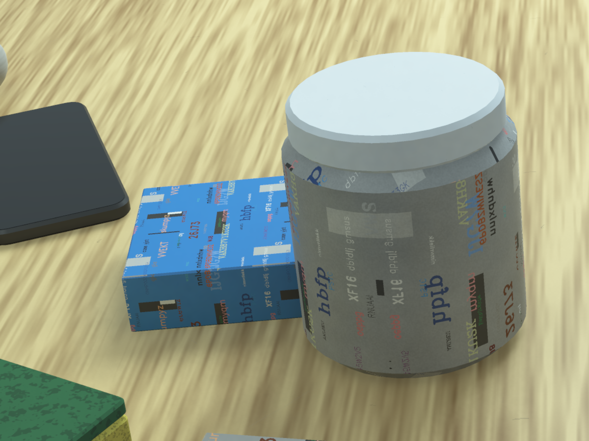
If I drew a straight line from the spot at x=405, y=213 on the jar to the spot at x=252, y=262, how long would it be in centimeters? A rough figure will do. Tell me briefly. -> 10 centimetres or so.
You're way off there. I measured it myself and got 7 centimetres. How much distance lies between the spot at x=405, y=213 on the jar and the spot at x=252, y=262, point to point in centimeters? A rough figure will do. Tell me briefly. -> You said it's 7 centimetres.
